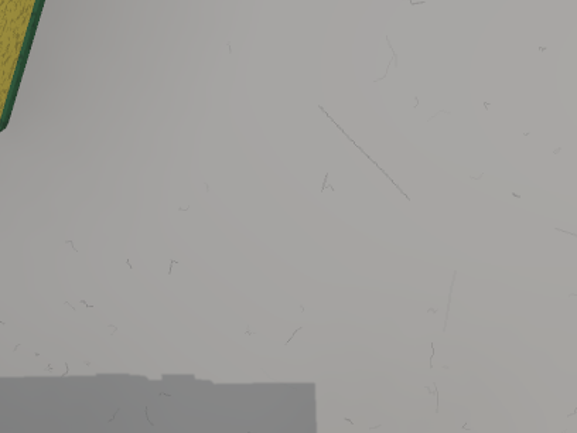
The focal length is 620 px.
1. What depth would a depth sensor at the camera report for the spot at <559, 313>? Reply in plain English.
0.149 m or so.
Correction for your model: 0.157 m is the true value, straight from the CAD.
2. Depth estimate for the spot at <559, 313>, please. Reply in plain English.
The answer is 0.157 m.
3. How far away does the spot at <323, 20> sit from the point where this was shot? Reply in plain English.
0.129 m.
